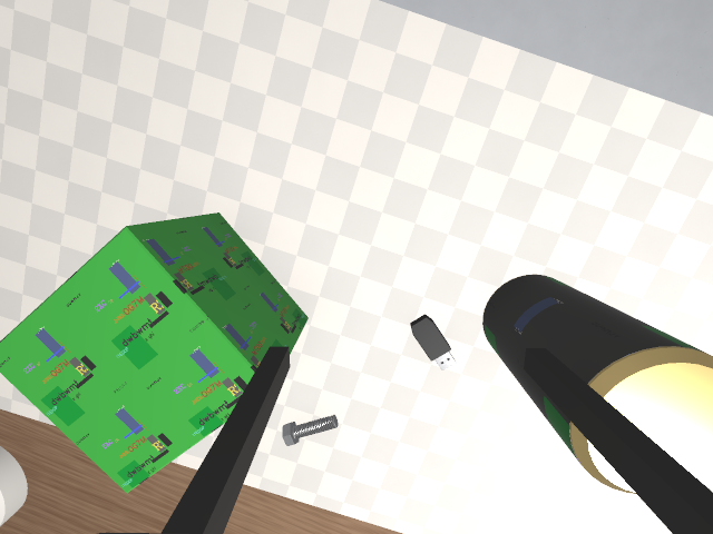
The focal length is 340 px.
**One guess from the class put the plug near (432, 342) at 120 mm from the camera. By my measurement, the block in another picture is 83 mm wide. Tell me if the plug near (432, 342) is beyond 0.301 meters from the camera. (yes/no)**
No.

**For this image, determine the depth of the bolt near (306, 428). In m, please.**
About 0.266 meters.

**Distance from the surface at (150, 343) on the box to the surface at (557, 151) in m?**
About 0.262 meters.

